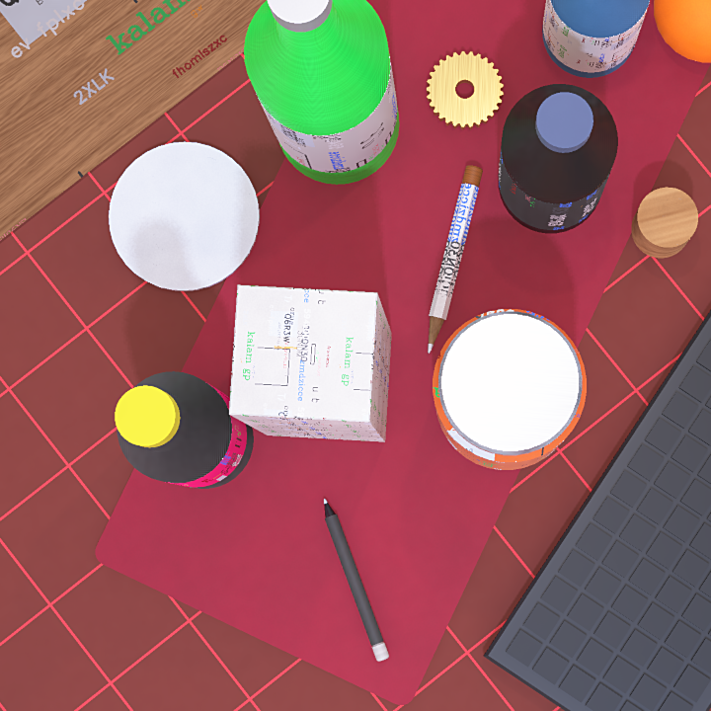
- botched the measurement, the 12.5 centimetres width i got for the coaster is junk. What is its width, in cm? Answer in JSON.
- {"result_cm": 9.1}
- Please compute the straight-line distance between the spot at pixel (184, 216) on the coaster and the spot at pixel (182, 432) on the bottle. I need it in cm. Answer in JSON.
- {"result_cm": 24.1}
